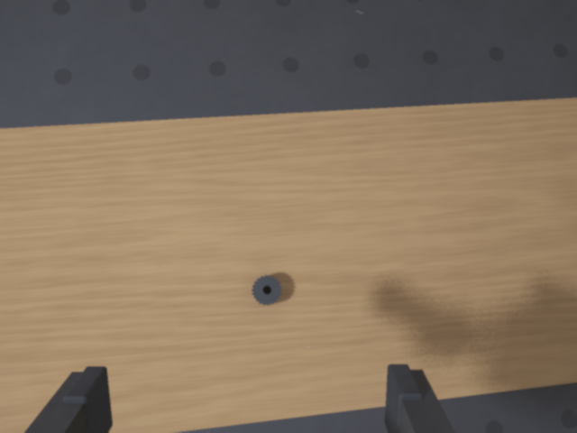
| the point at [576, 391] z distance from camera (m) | 0.333 |
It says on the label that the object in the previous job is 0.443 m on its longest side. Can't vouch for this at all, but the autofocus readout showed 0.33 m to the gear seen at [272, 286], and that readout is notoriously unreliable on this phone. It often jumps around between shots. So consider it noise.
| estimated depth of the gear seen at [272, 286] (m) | 0.31 |
